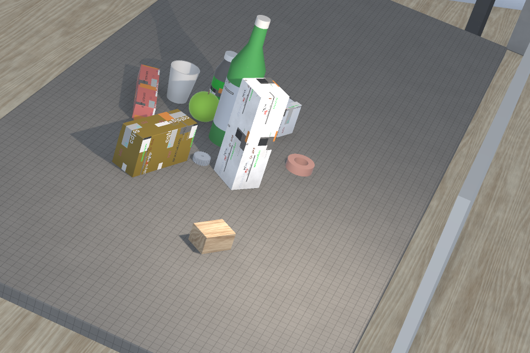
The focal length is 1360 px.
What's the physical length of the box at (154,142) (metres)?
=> 0.18
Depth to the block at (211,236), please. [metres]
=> 2.56
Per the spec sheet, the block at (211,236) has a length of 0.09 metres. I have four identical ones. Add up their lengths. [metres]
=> 0.36
